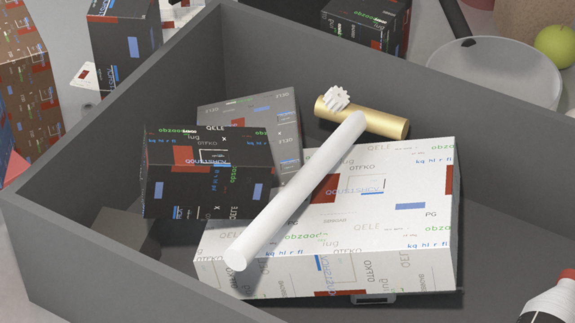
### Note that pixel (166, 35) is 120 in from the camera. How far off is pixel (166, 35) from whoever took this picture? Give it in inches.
120 in.

